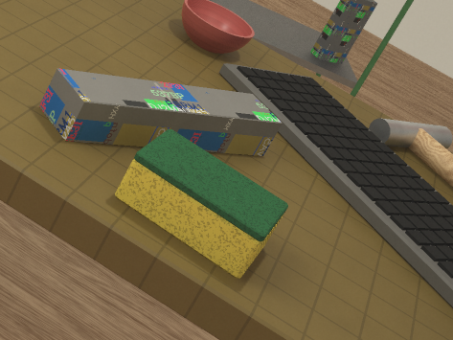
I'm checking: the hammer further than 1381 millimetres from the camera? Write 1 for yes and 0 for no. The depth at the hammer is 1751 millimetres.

1

